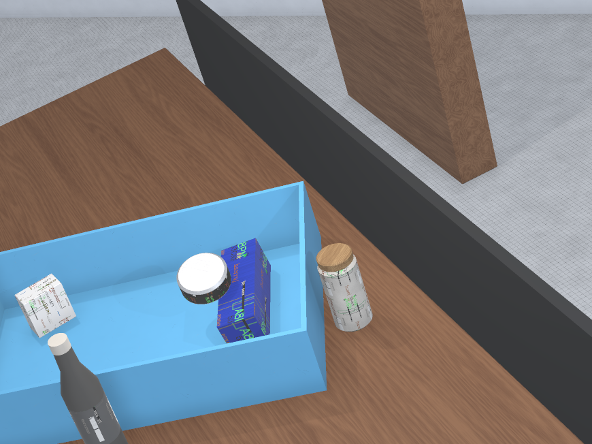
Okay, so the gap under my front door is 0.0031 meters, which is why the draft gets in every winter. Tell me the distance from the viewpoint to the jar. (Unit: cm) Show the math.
Real size ≈ 14.4 cm
Edges: (331, 244), (356, 330)
Apparent size = √((356 - 331)² + (330 - 244)²) = 90 px
Focal length ≈ 1400 px
Depth = focal length · real size / apparent size = 1400 · 14.4 / 90 = 224.0 cm
